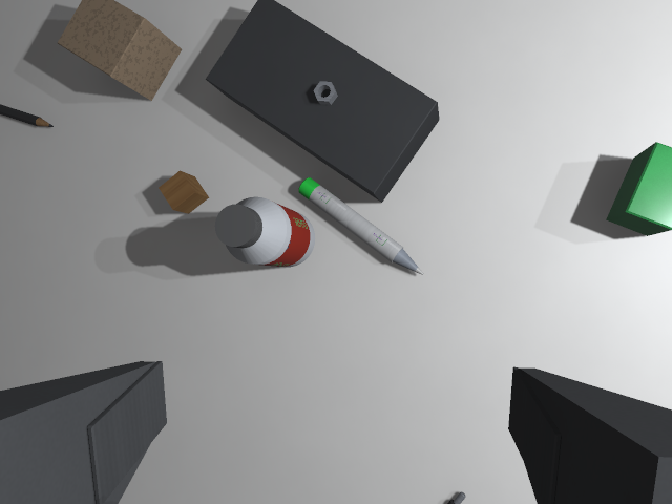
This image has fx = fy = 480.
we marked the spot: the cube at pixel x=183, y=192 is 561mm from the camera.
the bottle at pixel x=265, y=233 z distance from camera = 446mm
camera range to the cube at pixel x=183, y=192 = 561mm
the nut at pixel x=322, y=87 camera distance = 496mm
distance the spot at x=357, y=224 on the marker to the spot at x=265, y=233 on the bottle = 115mm
